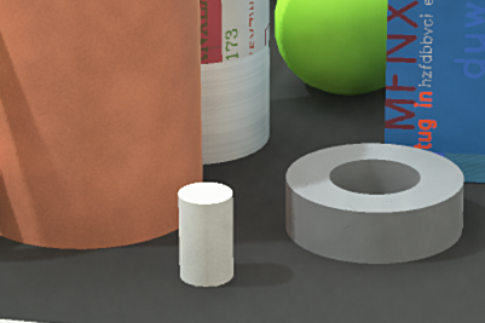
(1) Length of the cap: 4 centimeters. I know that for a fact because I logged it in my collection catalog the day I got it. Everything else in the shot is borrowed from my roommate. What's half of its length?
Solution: That would be 2 centimeters.
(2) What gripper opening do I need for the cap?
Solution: Measured across, the cap comes to 2.1 centimeters.
